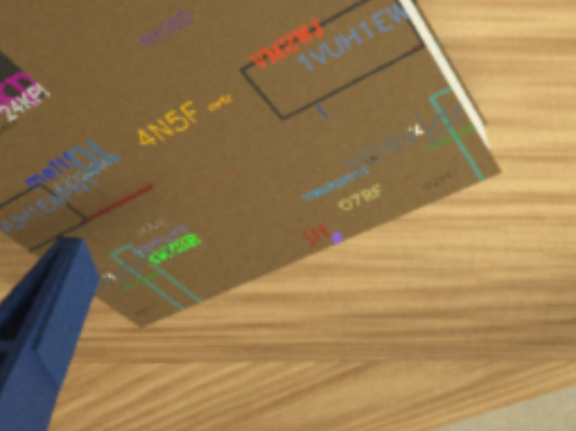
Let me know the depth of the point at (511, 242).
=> 27.3 cm.
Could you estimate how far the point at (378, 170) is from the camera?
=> 21 cm.
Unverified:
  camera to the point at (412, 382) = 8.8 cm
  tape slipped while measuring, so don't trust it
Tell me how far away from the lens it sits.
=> 35.7 cm.
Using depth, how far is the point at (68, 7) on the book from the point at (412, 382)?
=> 26.6 cm.
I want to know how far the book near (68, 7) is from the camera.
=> 17.5 cm.
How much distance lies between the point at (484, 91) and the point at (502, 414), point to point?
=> 158.8 cm.
